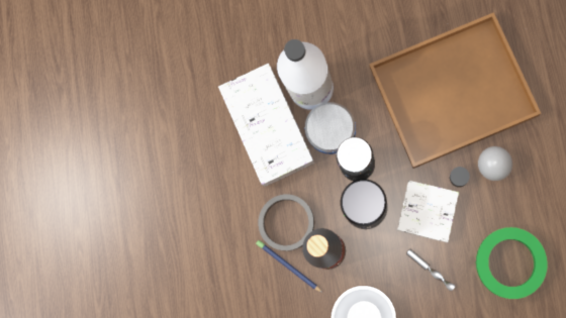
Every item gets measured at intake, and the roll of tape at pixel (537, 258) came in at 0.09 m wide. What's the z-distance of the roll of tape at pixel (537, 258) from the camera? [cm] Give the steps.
Real span ~ 9.0 cm, as given
Edges: (486, 237), (537, 288)
Span in the image = sqrt((537 - 486)**2 + (288 - 237)**2) = 72 px
Focal length ~ 1020 px
Depth = focal length * real span / span in the image = 1020 * 9.0 / 72 = 127.5 cm
